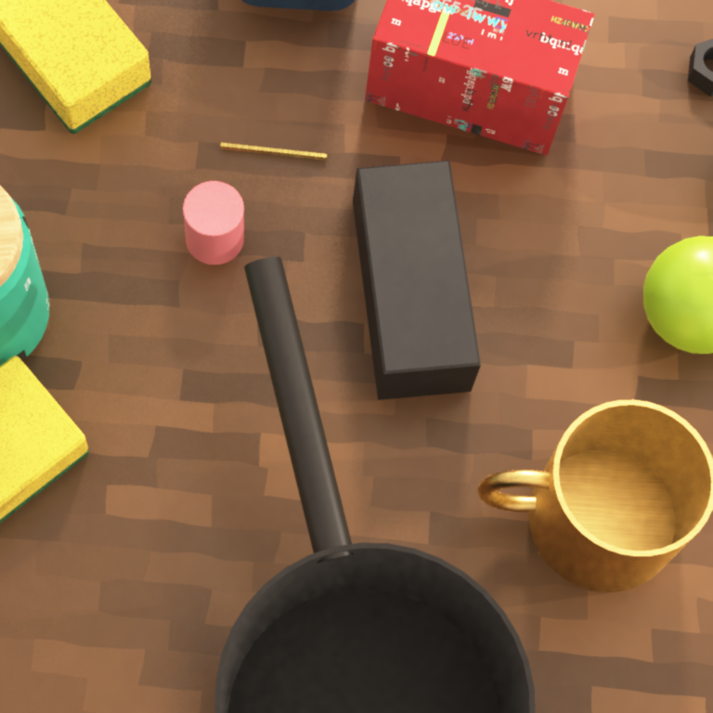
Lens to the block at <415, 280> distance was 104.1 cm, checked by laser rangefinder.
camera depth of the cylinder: 106.1 cm
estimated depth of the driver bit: 112.3 cm
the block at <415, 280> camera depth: 104.1 cm
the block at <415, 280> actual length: 14.4 cm
